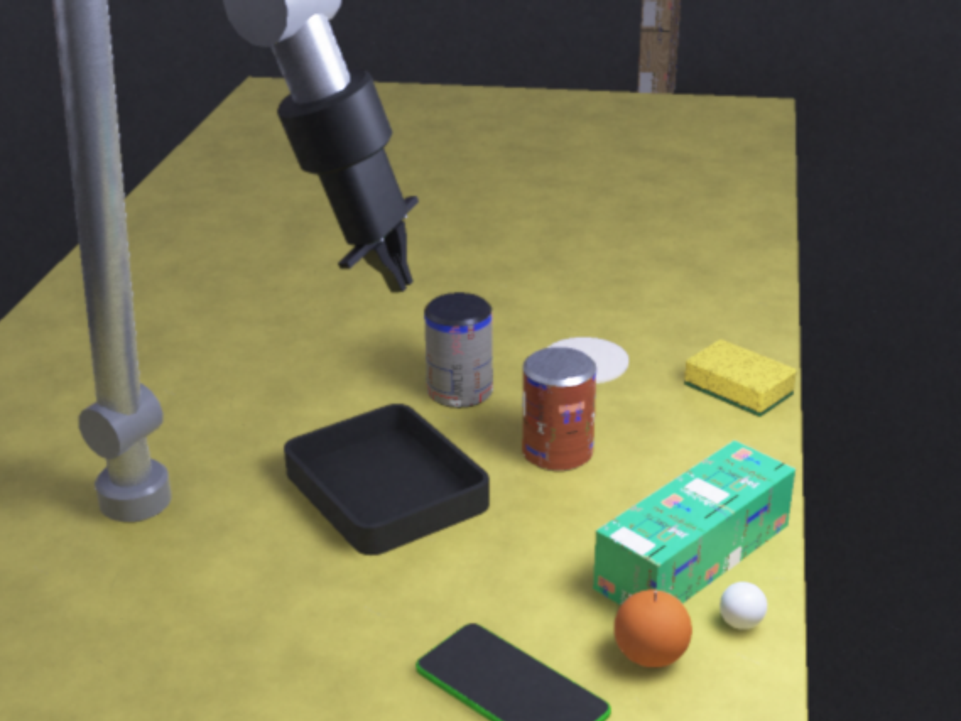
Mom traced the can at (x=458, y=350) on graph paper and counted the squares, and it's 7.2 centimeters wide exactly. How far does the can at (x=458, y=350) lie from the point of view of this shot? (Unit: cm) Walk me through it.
Physical size = 7.2 cm (your figure)
Endpoints: (426, 350), (492, 350)
Size in pixels = 492 − 426 = 66 px
Focal length ≈ 1340 px
Distance = focal length × physical size ÷ size in pixels = 1340 × 7.2 ÷ 66 = 146.2 cm
